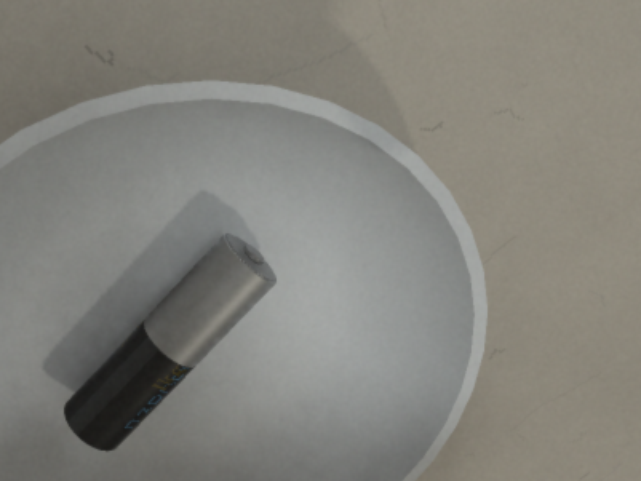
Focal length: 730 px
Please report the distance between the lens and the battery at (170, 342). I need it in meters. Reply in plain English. Along the camera's viewing axis, the battery at (170, 342) is 0.143 m out.
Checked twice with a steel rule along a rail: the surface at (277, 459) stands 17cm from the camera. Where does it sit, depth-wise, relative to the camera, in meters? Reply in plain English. The distance from the camera to the surface at (277, 459) is 0.17 m.
